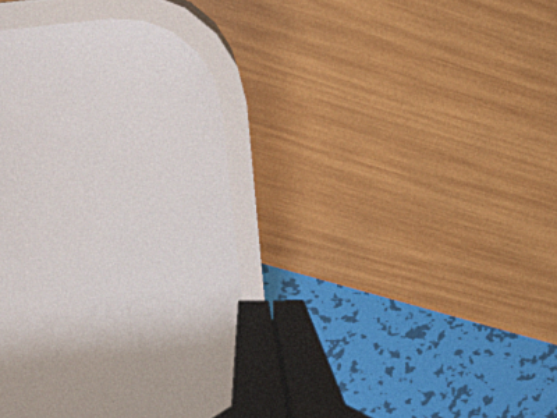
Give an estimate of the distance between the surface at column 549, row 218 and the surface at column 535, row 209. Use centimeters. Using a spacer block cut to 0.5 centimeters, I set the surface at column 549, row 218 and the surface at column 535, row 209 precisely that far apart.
0.5 centimeters.

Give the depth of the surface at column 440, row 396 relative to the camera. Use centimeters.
Roughly 19 centimeters.

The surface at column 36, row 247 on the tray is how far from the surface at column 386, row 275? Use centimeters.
Roughly 9.8 centimeters.

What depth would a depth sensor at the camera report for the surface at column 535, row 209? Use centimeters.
Roughly 16.9 centimeters.

